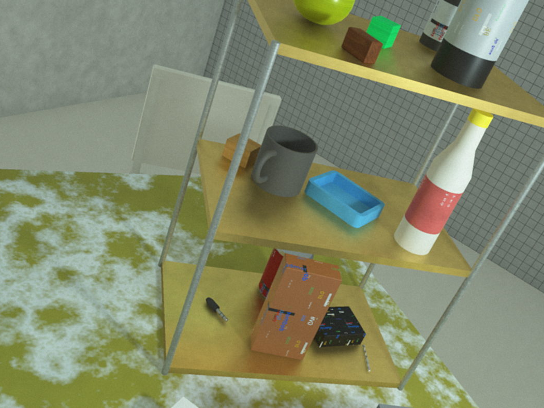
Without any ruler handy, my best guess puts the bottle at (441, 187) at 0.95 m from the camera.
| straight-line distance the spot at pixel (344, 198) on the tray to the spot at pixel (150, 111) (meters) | 1.101 |
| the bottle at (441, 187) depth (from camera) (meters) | 0.841 |
